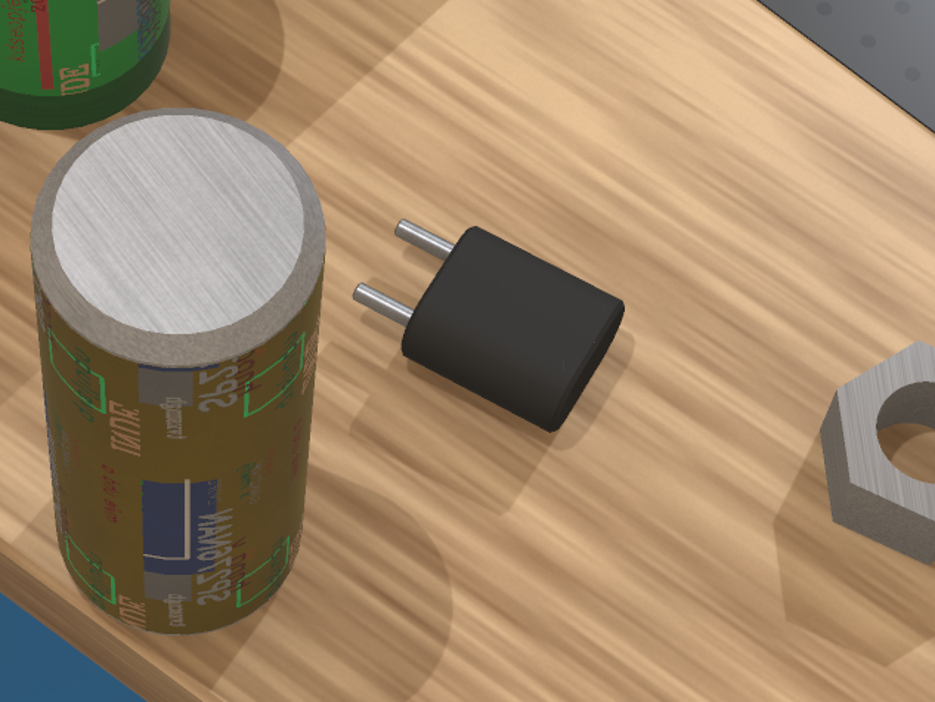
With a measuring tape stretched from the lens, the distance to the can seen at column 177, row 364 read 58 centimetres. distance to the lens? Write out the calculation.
Depth = 58.0 cm (given)
Answer: 58.0 cm
